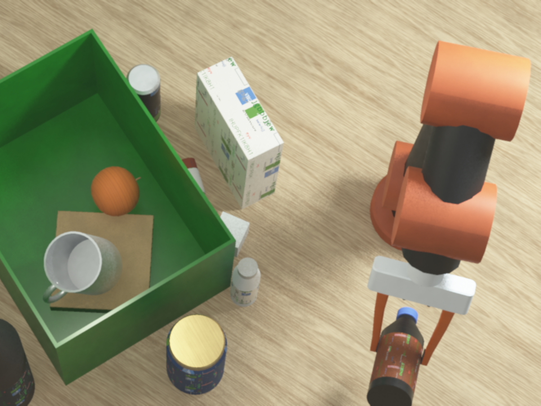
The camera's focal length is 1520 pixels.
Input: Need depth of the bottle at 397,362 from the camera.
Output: 2.09 m
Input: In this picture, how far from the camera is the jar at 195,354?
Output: 2.19 m
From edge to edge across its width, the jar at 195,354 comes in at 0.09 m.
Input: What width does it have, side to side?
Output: 0.09 m
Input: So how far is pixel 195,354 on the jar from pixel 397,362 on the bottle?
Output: 0.3 m
